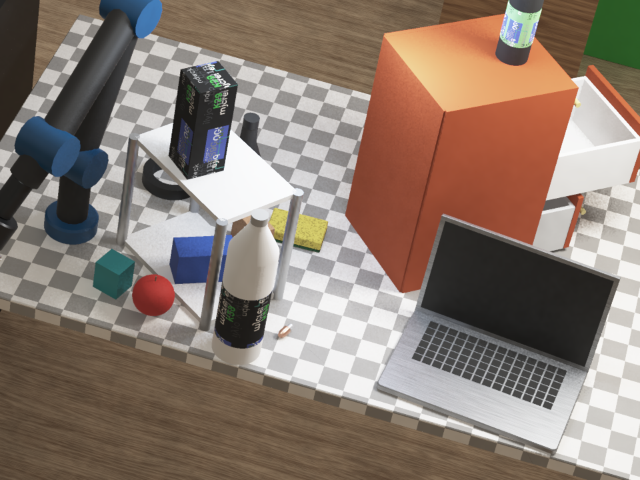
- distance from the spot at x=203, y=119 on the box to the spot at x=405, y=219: 0.5 meters
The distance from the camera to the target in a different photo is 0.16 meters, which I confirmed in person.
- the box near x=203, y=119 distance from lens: 3.6 meters
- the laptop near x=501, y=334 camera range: 3.8 meters
